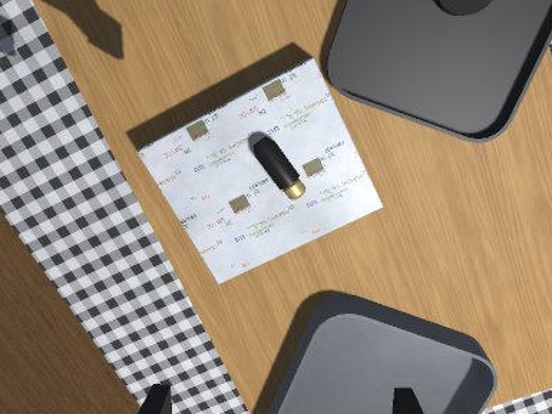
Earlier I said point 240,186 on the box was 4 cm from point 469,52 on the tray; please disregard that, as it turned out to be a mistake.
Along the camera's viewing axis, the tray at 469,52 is 44 cm out.
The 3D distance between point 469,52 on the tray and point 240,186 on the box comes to 23 cm.
